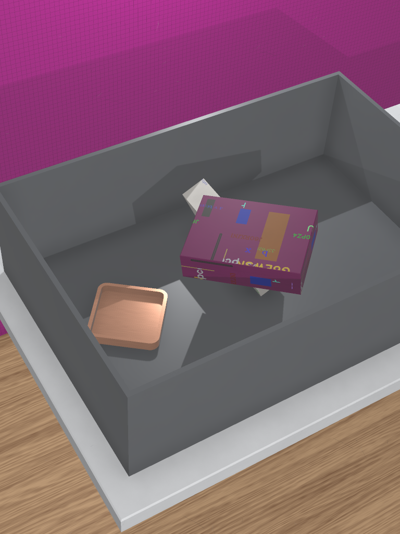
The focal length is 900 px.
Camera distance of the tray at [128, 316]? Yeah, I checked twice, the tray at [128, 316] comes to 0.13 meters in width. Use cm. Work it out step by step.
Physical size ~ 13.0 cm (given)
Endpoints: (92, 311), (163, 320)
Size in the image = sqrt((163 - 92)**2 + (320 - 311)**2) = 72 px
Depth = focal length * physical size / size in the image = 900 * 13.0 / 72 = 162.5 cm
